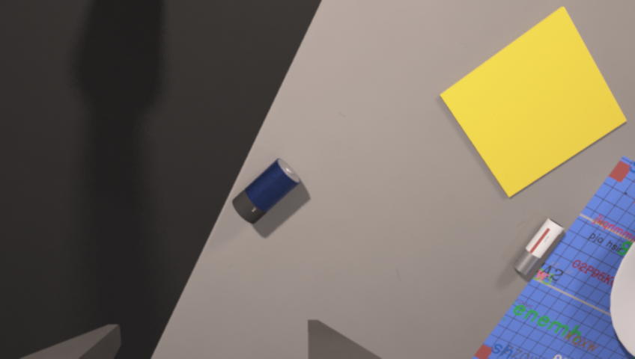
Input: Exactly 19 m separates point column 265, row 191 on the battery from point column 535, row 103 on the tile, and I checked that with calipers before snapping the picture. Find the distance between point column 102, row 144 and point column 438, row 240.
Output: About 0.915 m.
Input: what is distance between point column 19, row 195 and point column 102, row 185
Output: About 0.206 m.
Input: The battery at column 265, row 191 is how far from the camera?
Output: About 0.351 m.
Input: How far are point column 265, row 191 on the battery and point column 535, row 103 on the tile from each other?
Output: About 0.217 m, going by the photo. Is 19 m a typo?
